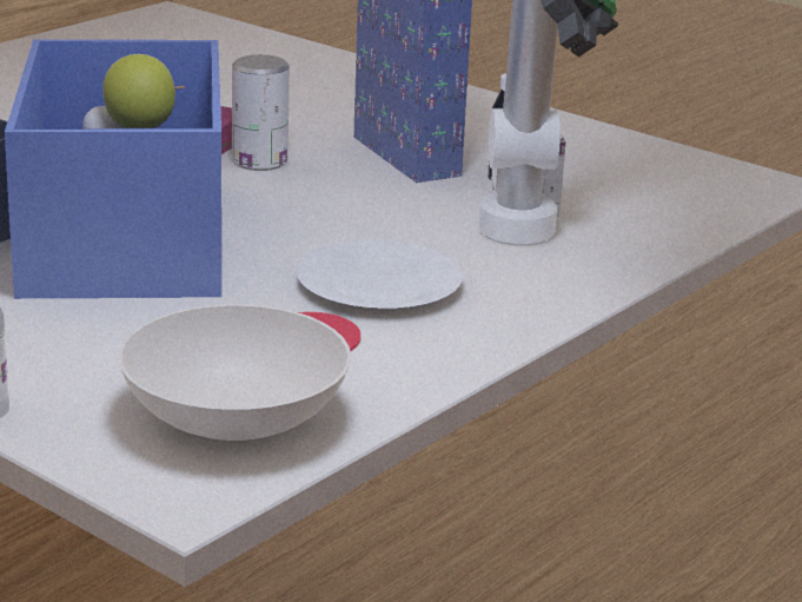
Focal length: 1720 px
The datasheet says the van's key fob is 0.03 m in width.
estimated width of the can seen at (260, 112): 0.06 m
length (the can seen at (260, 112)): 0.13 m
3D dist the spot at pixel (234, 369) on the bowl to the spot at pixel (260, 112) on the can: 0.52 m
